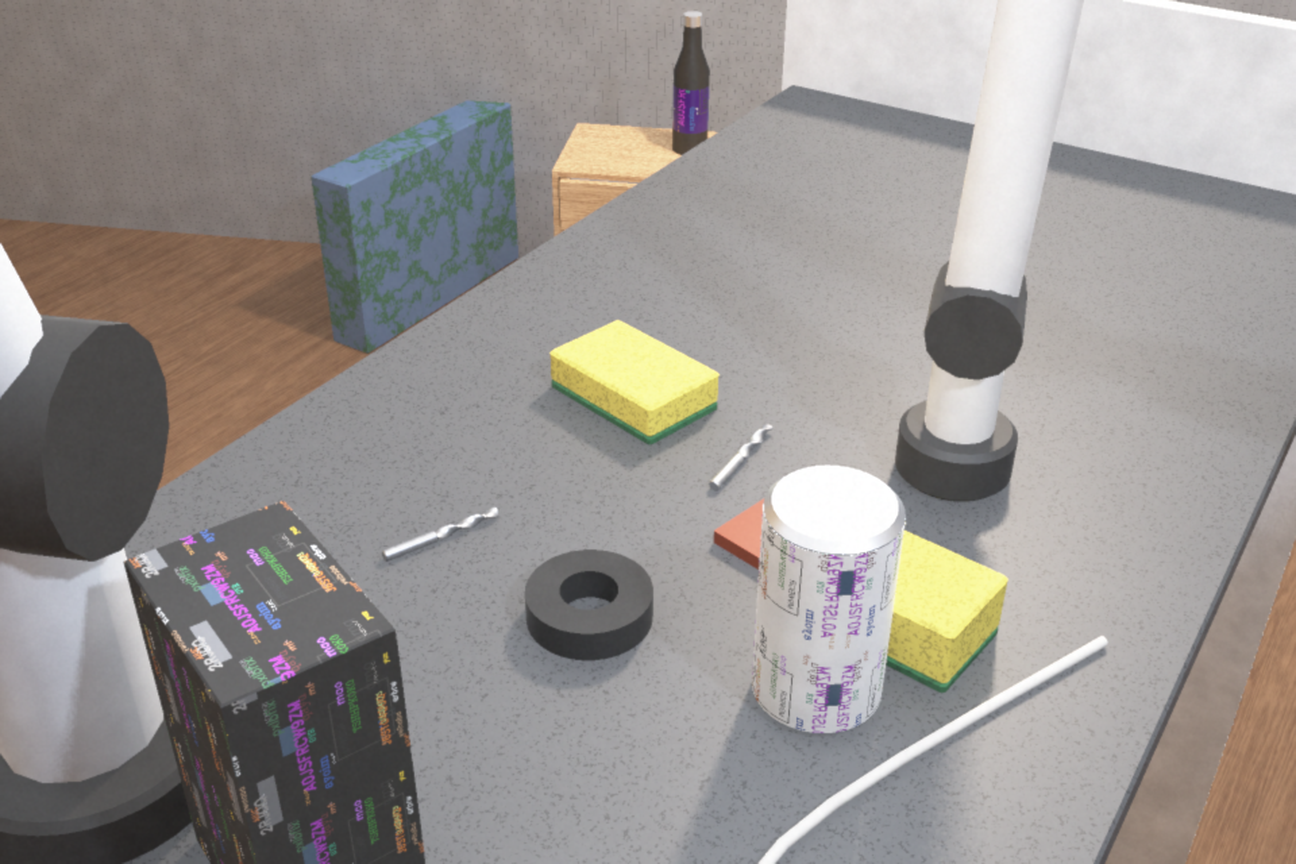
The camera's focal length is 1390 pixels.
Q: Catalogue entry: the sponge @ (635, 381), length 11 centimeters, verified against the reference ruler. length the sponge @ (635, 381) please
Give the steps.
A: Real size ≈ 11.0 cm (your figure)
There's nothing to calculate: the length is 11.0 cm.
